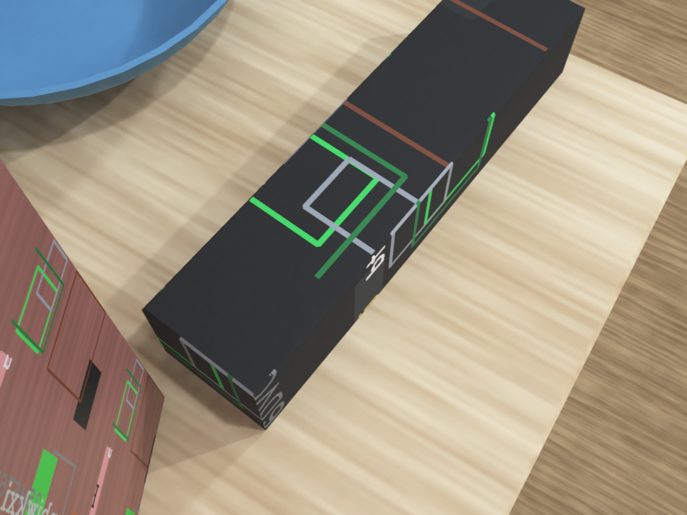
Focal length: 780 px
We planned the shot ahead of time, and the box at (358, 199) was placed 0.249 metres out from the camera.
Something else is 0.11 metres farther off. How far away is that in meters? 0.359 metres
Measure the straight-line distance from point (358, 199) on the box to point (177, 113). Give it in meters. approximately 0.101 metres
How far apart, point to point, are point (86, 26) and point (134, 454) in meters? approximately 0.189 metres
